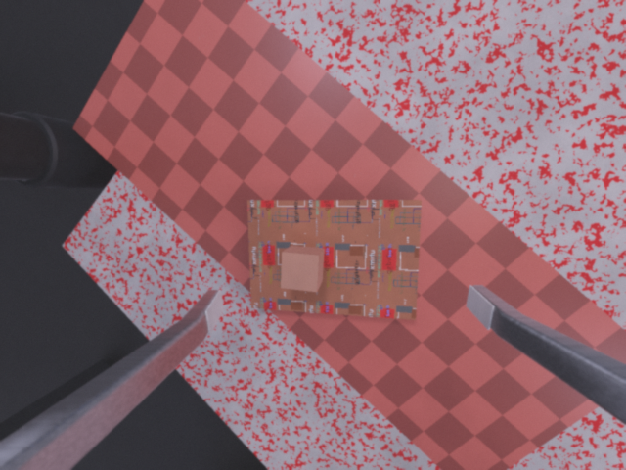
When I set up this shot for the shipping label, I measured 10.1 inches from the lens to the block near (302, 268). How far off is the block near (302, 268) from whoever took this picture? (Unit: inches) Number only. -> 10.1
